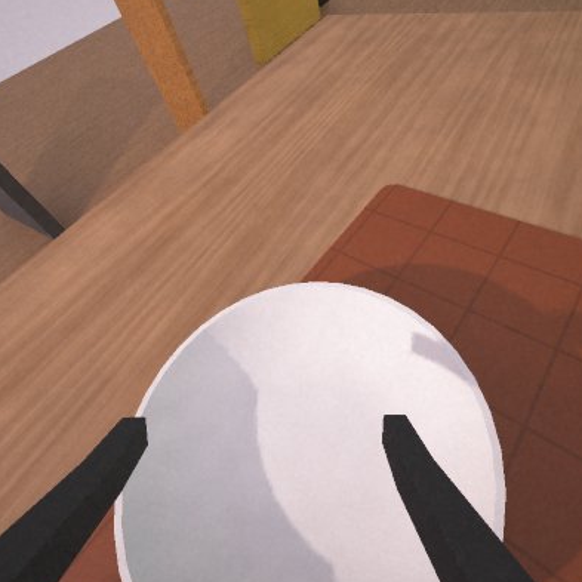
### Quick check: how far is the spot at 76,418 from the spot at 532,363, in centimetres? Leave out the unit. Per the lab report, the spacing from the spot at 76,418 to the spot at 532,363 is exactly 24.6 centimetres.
24.6

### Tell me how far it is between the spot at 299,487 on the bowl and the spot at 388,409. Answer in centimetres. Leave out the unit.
5.2

